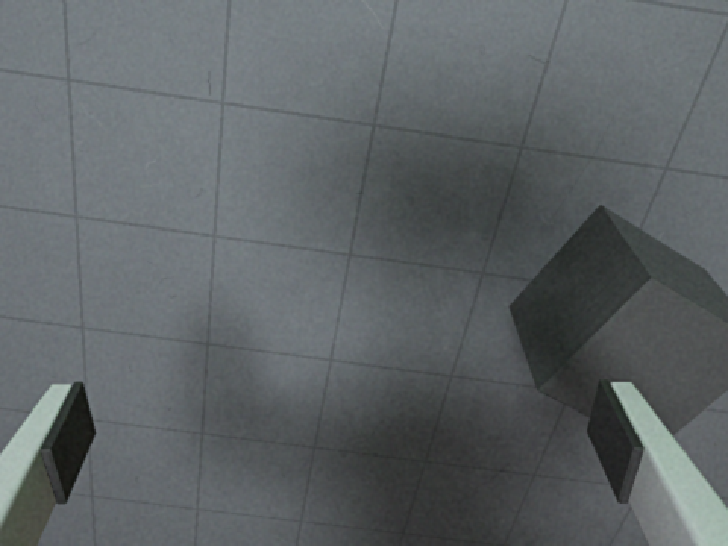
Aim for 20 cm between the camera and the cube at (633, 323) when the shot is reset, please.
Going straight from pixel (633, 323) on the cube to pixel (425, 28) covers 11.4 cm.
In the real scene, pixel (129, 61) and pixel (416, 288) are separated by 13.4 cm, point to point.
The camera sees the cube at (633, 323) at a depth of 21.9 cm.
